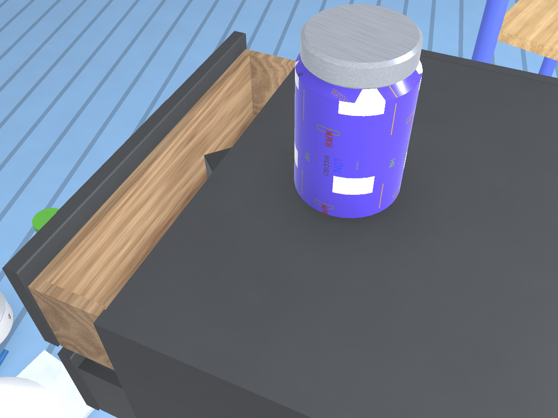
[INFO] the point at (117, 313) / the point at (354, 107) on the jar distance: 16.5cm
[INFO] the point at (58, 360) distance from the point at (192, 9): 79.2cm
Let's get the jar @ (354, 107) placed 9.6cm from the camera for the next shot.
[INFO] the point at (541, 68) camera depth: 84.7cm
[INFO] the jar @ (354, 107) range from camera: 28.7cm
